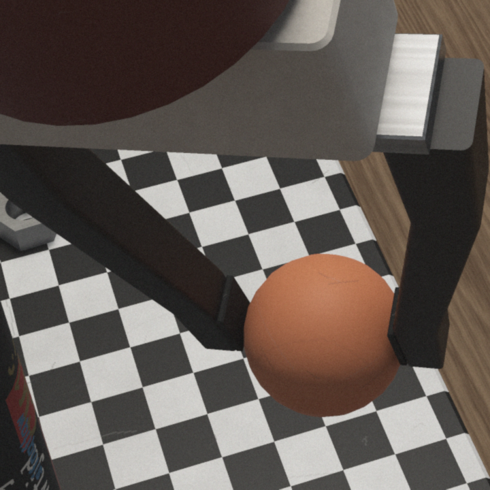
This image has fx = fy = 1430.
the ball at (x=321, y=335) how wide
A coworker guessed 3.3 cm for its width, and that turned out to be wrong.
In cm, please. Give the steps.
Distance: about 36.6 cm
Opposite edges: (243, 342), (387, 329)
Size in pixels = sqrt((387 - 243)^2 + (342 - 329)^2) = 145 px
True size = distance * size in pixels / focal length = 36.6 * 145 / 1430 = 3.7 cm
